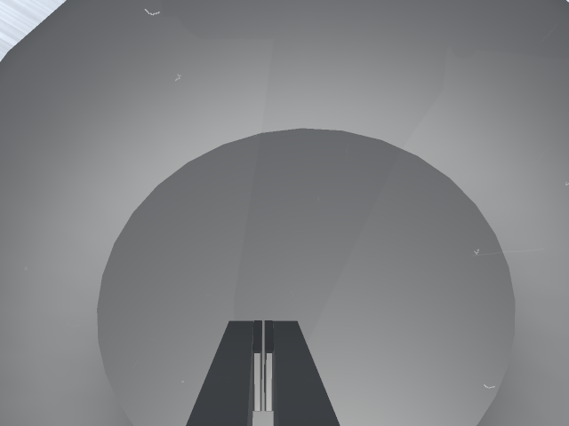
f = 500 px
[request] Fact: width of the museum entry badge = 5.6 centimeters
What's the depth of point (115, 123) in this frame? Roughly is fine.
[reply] 12 centimeters.
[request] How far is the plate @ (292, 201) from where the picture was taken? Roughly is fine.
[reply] 13 centimeters.
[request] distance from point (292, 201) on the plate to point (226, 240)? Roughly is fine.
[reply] 2 centimeters.
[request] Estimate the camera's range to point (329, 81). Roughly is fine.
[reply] 12 centimeters.
